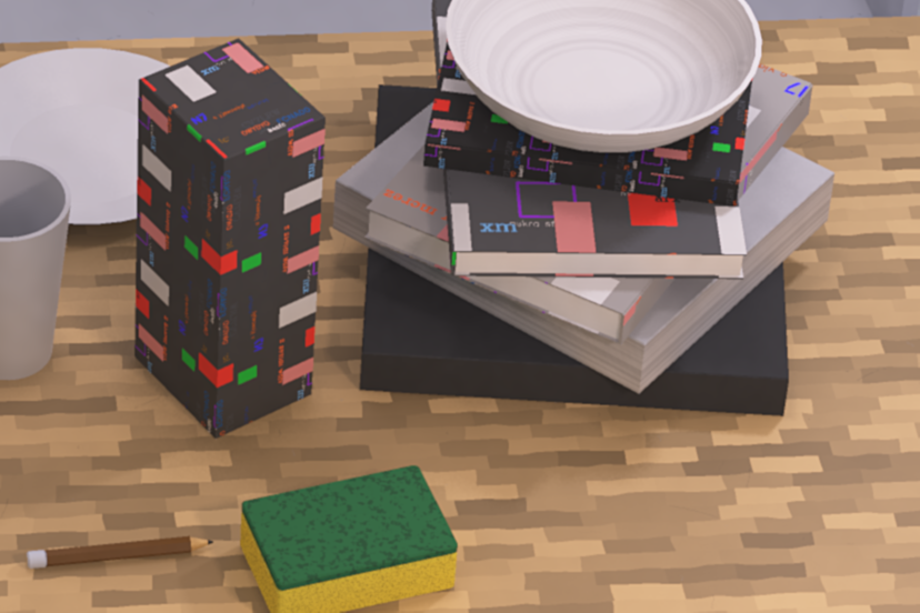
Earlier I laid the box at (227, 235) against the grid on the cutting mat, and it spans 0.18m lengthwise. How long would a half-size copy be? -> 0.09m
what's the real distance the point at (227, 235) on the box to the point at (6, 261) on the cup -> roughly 0.11m
